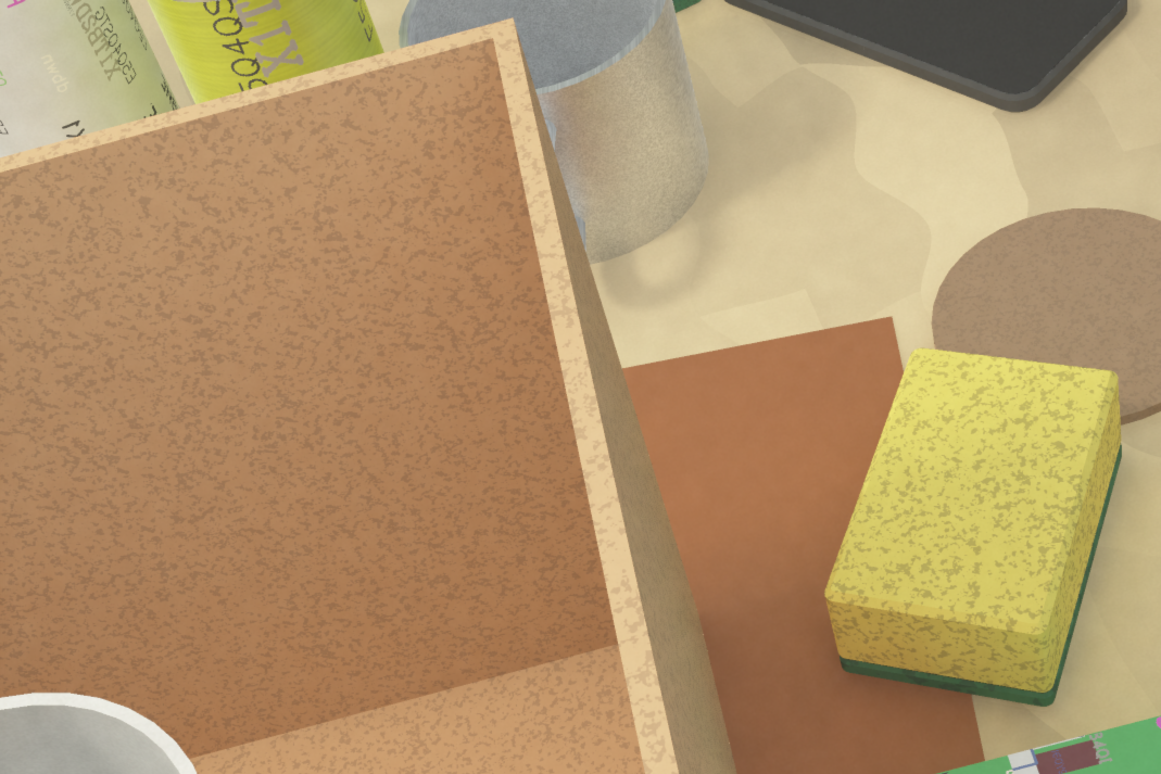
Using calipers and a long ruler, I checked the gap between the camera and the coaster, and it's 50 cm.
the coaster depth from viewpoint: 50 cm.
